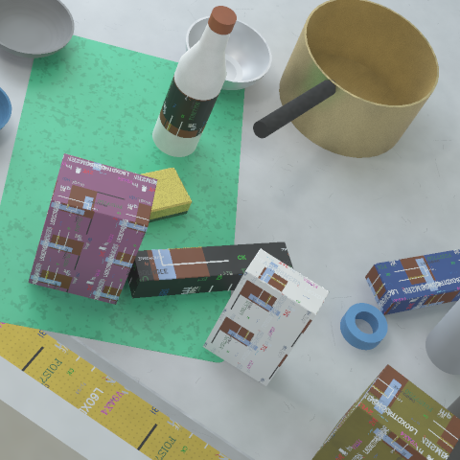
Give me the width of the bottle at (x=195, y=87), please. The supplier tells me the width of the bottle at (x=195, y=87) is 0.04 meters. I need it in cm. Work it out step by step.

Real size = 4.0 cm (as stated)
Answer: 4.0 cm
